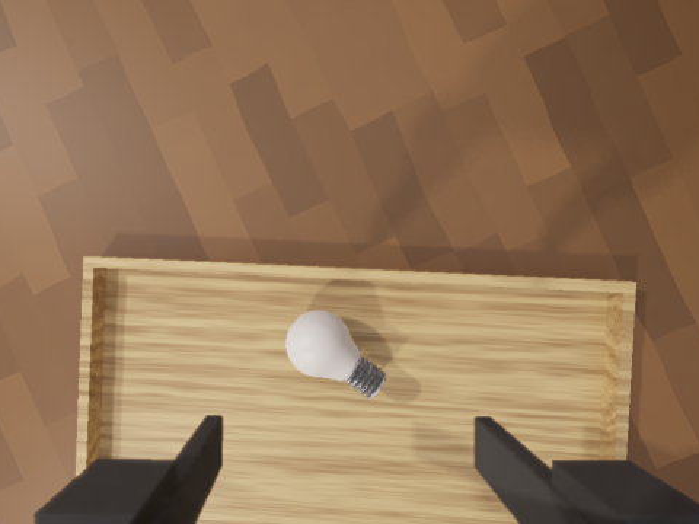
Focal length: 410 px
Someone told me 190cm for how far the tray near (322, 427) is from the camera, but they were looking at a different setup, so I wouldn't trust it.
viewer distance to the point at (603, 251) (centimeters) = 19.1
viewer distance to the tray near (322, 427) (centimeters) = 18.5
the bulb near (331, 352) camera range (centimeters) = 15.8
